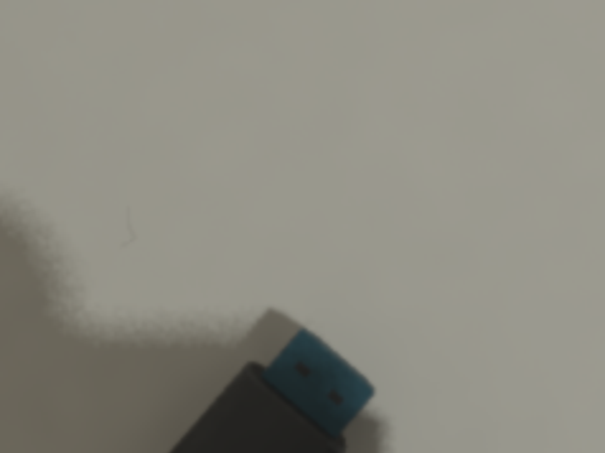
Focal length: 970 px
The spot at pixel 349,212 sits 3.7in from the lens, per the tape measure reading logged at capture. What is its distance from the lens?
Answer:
The stated value is 3.7in.
